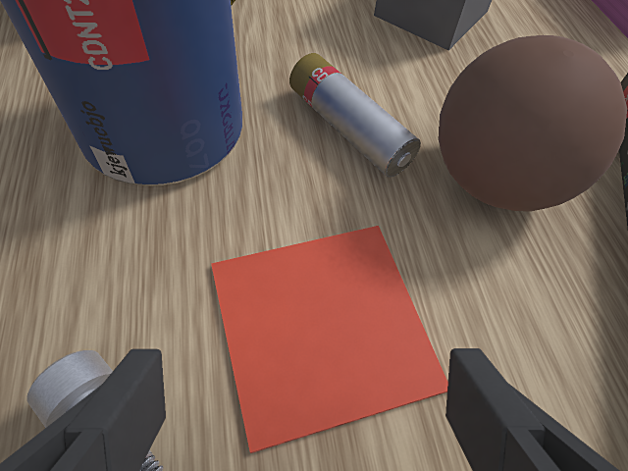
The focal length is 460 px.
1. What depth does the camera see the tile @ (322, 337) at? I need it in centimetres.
16.5
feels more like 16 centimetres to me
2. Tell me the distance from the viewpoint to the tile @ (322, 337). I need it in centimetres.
16.5
